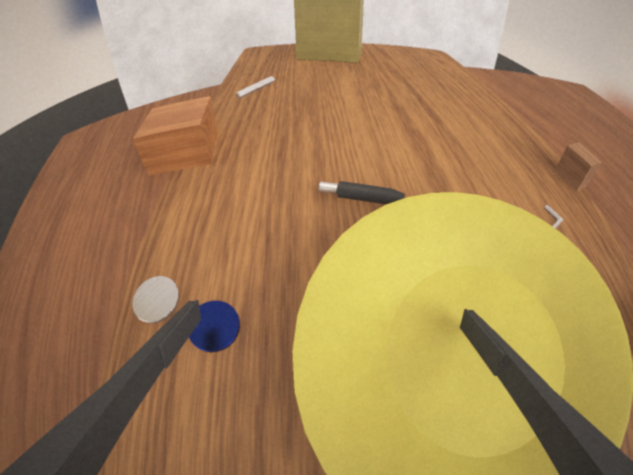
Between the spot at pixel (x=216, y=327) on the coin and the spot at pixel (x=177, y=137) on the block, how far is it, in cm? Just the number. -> 12.1
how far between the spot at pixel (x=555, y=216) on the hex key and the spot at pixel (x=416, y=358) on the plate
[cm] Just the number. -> 13.9
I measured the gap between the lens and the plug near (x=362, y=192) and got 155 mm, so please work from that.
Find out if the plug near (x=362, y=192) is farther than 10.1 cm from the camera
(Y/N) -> Y
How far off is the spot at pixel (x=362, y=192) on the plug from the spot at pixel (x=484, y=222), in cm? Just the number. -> 6.4
